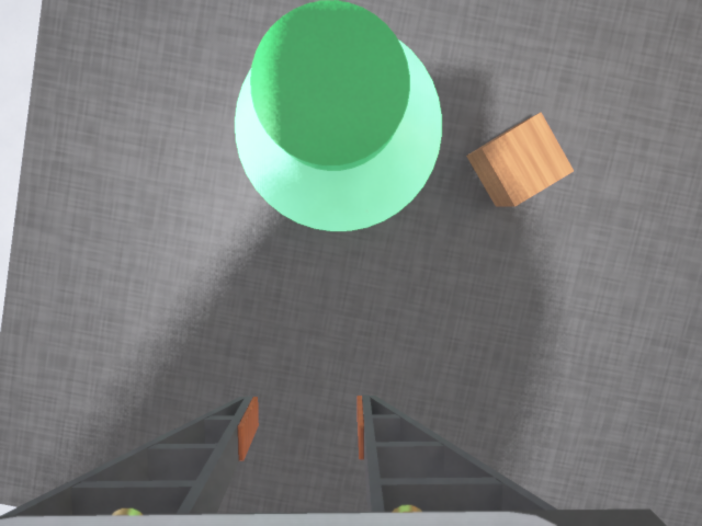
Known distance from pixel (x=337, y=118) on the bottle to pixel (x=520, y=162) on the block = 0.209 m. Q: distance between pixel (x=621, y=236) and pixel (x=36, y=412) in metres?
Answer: 0.447 m
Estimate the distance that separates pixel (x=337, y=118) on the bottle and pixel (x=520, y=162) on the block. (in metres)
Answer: 0.209 m
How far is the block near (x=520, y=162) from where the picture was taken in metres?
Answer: 0.302 m
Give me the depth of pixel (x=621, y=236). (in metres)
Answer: 0.349 m
